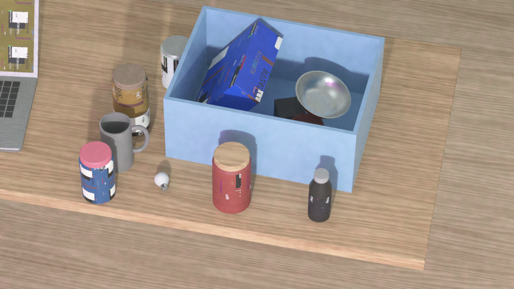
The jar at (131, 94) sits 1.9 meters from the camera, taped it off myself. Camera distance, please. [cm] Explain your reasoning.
Depth: about 190.0 cm (given)
Answer: 190.0 cm
